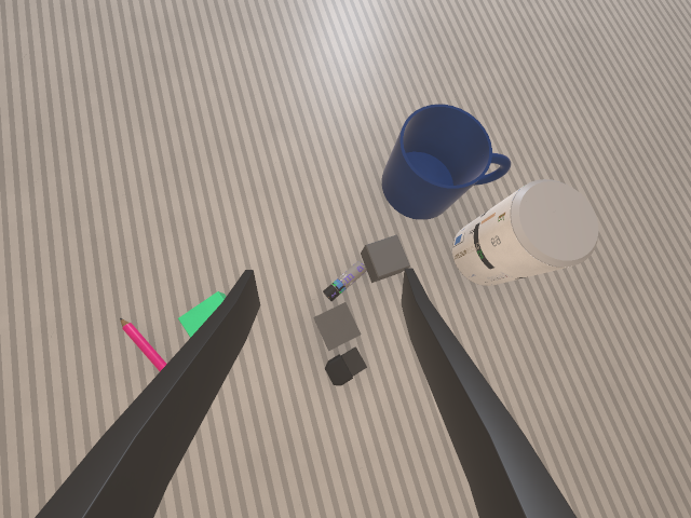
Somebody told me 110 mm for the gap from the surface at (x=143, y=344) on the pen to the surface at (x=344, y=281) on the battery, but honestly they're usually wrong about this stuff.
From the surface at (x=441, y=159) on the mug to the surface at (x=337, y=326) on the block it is 235 mm.
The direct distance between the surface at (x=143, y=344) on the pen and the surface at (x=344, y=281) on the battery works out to 198 mm.
